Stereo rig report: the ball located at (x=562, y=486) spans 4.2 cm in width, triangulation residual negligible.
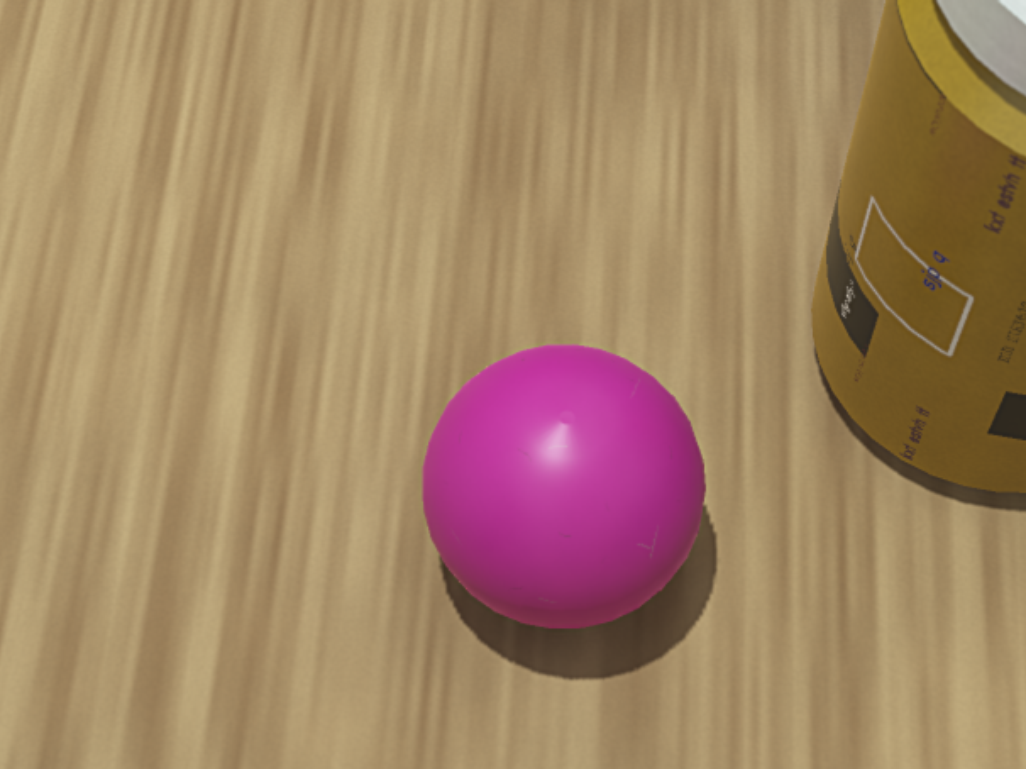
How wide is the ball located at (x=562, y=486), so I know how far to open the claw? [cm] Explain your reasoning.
Physical size ~ 4.2 cm (your figure)
So the width is 4.2 cm.
